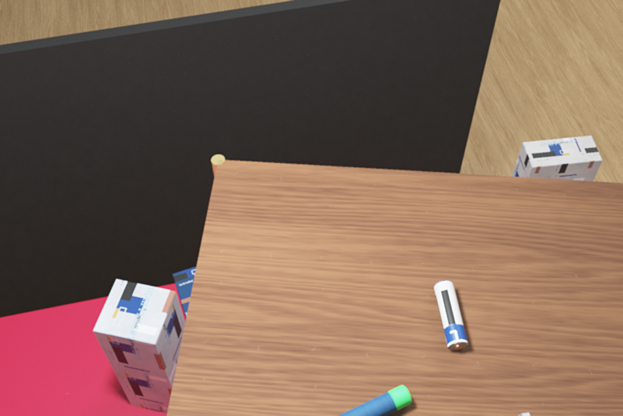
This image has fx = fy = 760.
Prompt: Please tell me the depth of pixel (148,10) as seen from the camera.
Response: 266 centimetres

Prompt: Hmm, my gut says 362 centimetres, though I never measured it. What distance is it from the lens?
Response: 266 centimetres

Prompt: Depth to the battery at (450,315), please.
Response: 54 centimetres

